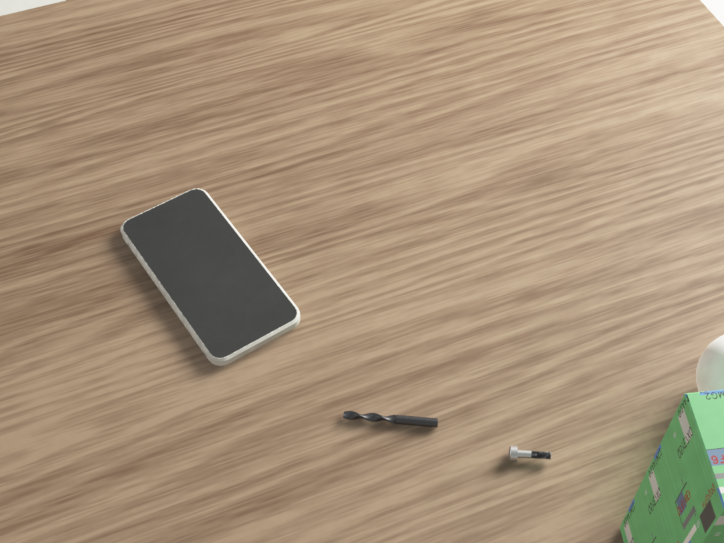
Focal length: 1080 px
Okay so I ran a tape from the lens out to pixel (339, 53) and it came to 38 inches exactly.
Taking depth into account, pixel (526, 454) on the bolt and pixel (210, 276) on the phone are 11 inches apart.
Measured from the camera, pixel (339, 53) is 38 inches away.
